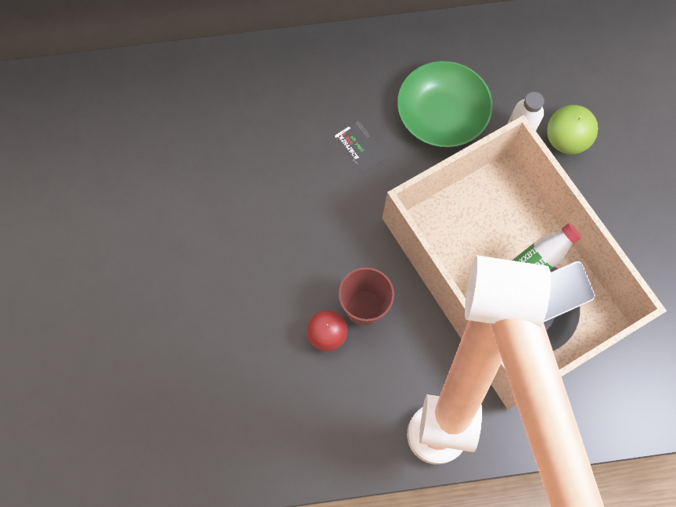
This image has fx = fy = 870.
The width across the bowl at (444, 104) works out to 0.16 meters.
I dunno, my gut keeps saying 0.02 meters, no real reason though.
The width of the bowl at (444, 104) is 0.16 meters.
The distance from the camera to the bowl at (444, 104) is 1.54 meters.
